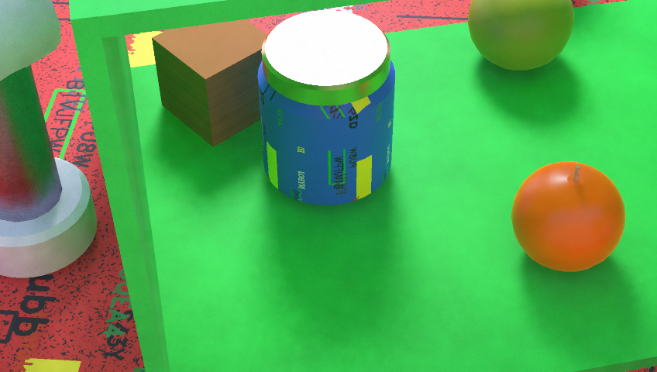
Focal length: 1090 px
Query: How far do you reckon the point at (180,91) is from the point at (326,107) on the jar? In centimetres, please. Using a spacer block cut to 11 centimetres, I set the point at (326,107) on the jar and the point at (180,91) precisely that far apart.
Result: 11
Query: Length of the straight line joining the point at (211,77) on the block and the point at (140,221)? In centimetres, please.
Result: 17.1
